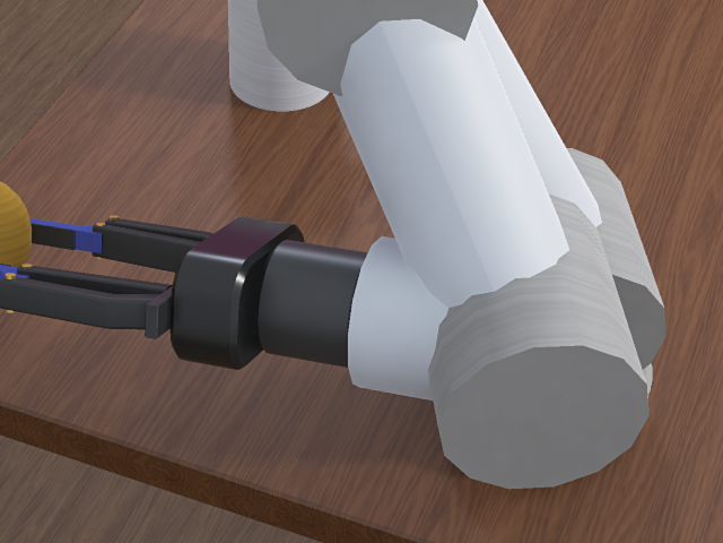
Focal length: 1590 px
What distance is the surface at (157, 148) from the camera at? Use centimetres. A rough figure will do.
104

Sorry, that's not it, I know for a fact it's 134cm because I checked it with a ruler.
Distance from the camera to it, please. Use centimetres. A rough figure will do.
134

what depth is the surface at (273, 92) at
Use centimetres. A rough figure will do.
137

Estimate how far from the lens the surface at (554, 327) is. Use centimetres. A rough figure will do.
82

